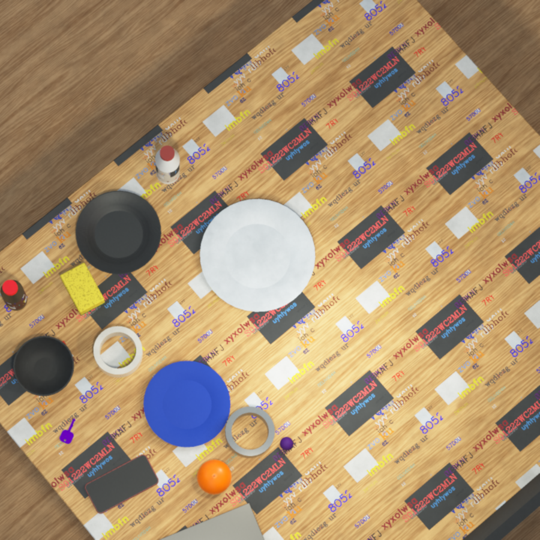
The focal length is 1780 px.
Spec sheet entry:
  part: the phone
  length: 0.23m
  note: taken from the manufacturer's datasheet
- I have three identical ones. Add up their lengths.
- 0.69m
